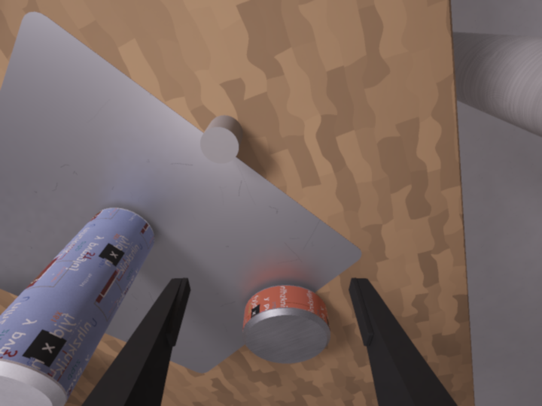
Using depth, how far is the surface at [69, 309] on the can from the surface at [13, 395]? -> The 3D distance between the surface at [69, 309] on the can and the surface at [13, 395] comes to 4.2 cm.
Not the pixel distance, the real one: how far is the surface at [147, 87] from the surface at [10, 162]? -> In the real scene, the surface at [147, 87] and the surface at [10, 162] are separated by 12.9 cm, point to point.
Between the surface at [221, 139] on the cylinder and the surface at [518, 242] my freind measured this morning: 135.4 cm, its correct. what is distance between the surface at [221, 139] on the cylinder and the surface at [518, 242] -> The segment joining the surface at [221, 139] on the cylinder and the surface at [518, 242] has a length of 135.4 cm.
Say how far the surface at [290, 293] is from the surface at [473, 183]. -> A string stretched from the surface at [290, 293] to the surface at [473, 183] would measure 98 cm.
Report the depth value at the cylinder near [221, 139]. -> The cylinder near [221, 139] is at a depth of 18.2 cm.
